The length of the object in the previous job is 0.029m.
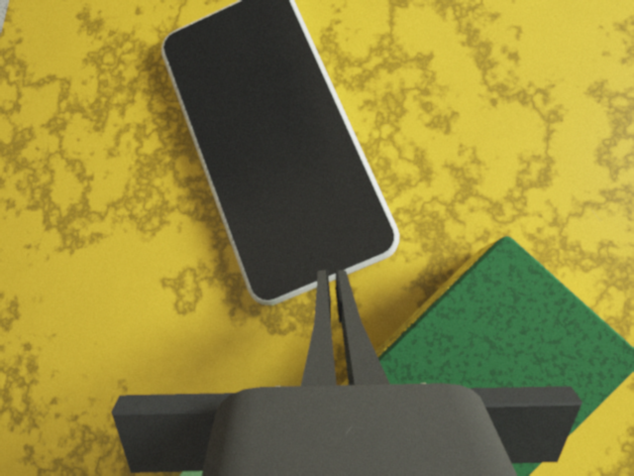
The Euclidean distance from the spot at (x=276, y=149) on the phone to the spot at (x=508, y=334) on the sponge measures 0.124m.
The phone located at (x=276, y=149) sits 0.196m from the camera.
